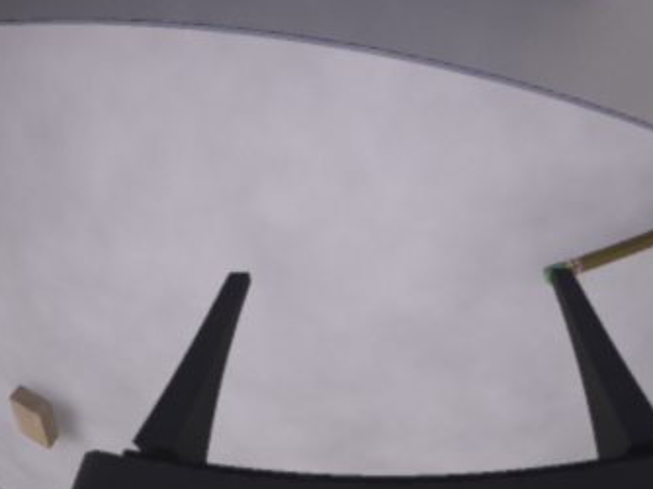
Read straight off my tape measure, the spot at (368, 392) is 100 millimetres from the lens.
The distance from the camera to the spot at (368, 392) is 100 millimetres.
